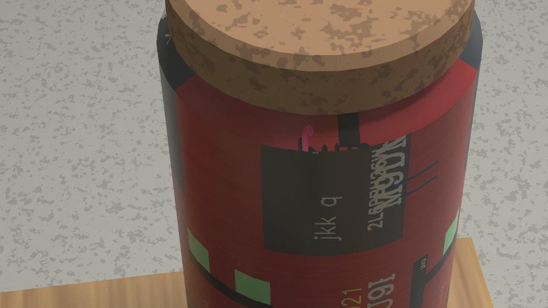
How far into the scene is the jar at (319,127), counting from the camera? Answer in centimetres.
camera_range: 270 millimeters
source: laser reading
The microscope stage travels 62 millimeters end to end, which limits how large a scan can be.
27 cm

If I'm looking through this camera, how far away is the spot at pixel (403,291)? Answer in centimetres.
About 31.8 cm

